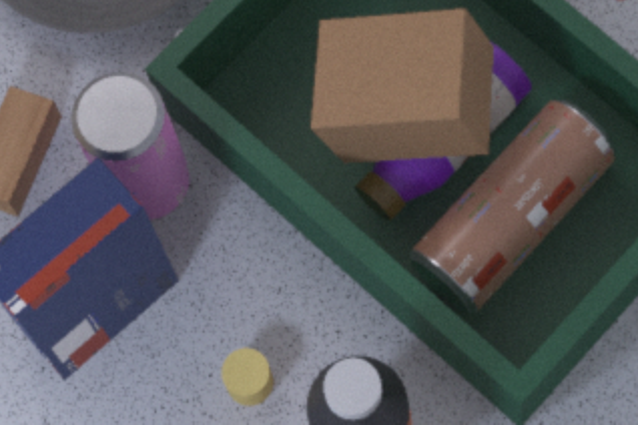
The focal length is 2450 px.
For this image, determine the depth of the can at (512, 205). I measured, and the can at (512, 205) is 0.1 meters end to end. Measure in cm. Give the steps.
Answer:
Actual span: about 10.0 cm, as given
Endpoints: (436, 289), (592, 120)
Apparent span = sqrt((592 - 436)^2 + (289 - 120)^2) = 230 px
Distance from the camera = focal length * actual span / apparent span = 2450 * 10.0 / 230 = 106.5 cm
